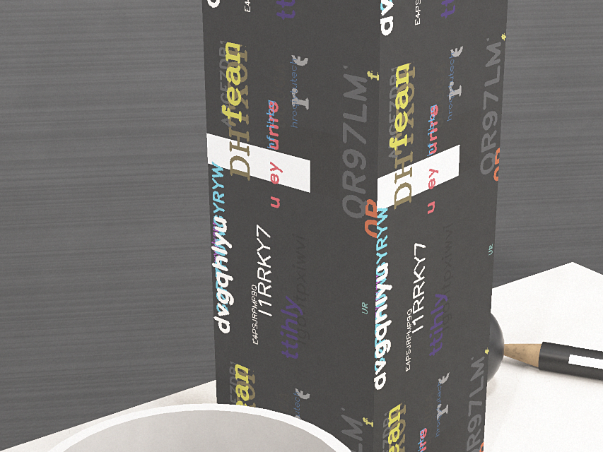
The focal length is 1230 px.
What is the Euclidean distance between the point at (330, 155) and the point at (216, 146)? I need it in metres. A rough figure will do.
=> 0.05 metres
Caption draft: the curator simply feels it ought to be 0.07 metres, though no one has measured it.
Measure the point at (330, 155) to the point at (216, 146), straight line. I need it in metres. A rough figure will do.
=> 0.05 metres
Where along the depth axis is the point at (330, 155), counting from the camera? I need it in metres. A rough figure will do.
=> 0.37 metres
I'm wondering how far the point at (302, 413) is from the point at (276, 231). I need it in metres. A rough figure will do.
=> 0.06 metres
